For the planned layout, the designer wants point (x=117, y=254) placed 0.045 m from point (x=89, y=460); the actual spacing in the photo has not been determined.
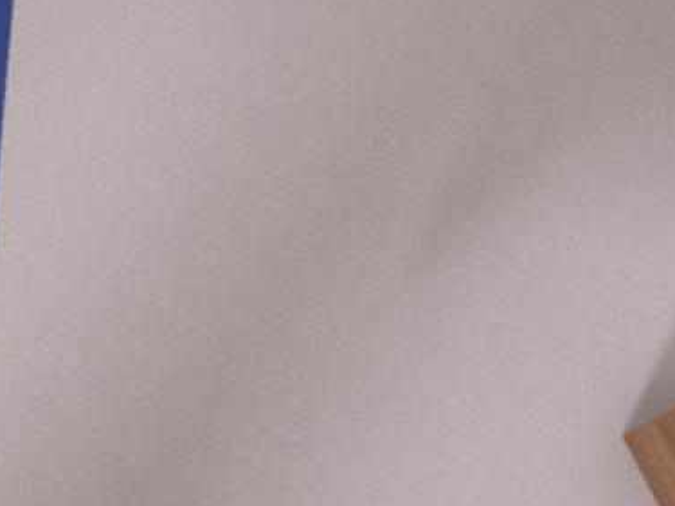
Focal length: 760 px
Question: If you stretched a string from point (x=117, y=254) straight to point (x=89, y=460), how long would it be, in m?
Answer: 0.062 m

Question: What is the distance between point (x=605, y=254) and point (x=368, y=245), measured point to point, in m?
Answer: 0.07 m

